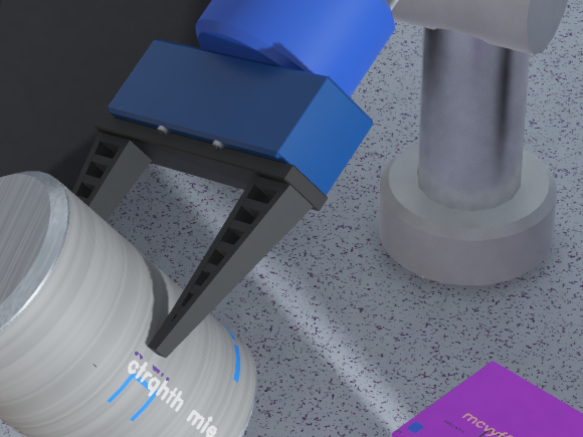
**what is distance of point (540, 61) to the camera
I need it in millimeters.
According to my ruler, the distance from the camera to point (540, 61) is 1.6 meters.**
1600

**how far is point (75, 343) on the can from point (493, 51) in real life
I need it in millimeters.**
444

